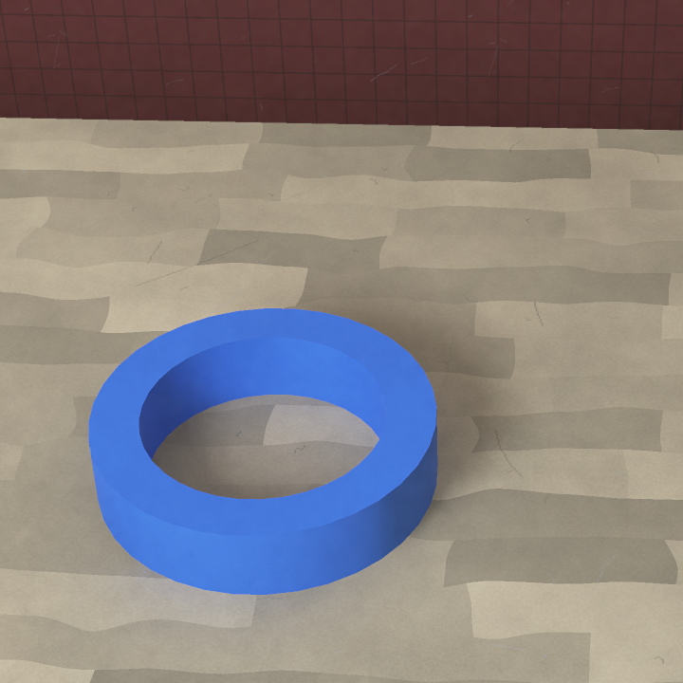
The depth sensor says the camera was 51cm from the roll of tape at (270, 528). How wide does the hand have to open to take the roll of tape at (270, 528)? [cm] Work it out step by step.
Distance from the camera = 51.0 cm (given)
Edge pixels: (90, 451), (436, 451)
Span in pixels = 436 − 90 = 346 px
Focal length ≈ 2040 px
Real span = distance from the camera × span in pixels / focal length = 51.0 × 346 / 2040 = 8.7 cm
